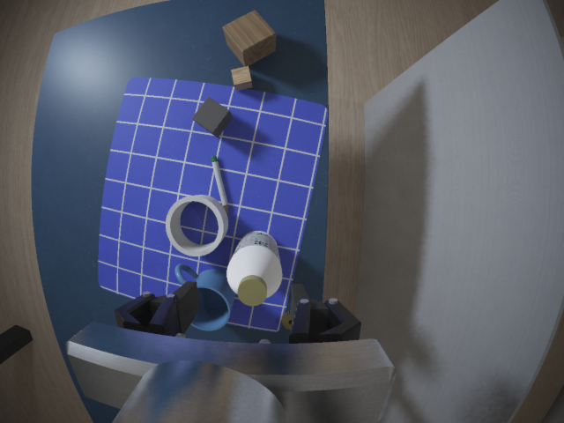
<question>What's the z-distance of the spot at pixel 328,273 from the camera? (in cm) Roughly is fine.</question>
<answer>about 117 cm</answer>
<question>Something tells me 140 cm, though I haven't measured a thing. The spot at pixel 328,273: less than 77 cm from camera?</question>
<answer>nope</answer>
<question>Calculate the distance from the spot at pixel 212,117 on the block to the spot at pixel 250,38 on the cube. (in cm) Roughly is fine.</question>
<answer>about 14 cm</answer>
